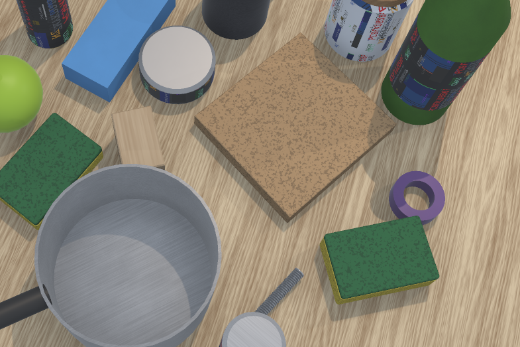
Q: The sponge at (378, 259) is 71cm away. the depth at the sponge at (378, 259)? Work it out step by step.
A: Distance from the camera = 71.0 cm (as stated)
No estimate is needed, so the answer is 71.0 cm.
